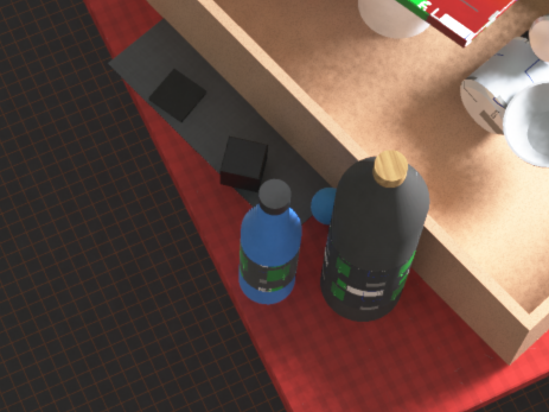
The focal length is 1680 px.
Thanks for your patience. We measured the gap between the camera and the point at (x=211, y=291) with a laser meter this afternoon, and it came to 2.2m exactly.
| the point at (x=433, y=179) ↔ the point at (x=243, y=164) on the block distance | 0.2m |
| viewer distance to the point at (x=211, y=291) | 2.2m |
